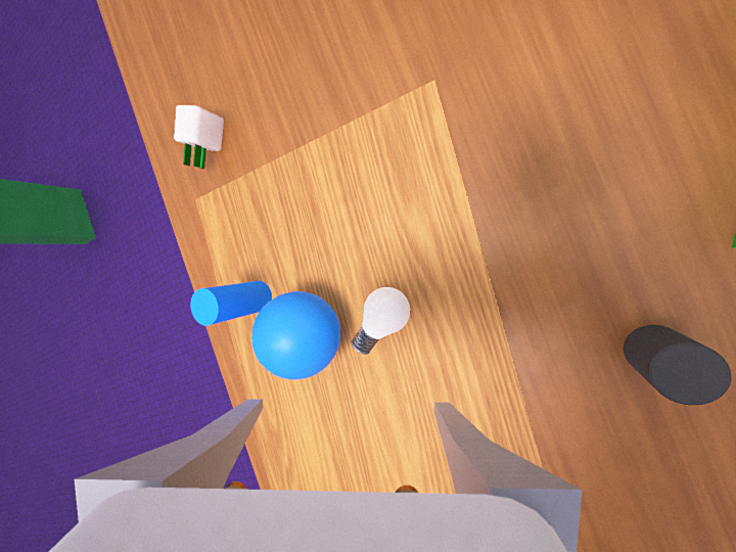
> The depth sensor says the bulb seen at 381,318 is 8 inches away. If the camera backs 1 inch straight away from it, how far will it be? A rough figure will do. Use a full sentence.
That comes to 9 inches.
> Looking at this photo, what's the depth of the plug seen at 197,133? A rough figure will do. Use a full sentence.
Measured from the camera, the plug seen at 197,133 is 10 inches away.
